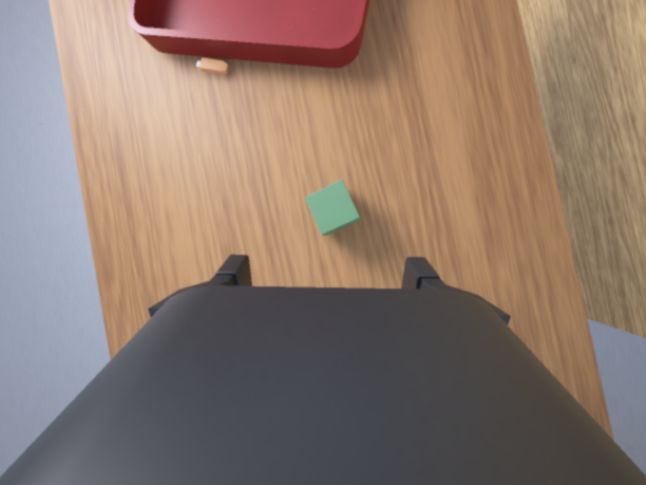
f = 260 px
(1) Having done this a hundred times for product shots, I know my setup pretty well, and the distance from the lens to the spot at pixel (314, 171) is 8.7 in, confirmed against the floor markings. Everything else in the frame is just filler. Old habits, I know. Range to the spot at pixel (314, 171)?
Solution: 8.7 in
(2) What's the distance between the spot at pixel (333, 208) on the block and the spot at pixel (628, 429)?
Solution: 35.3 in
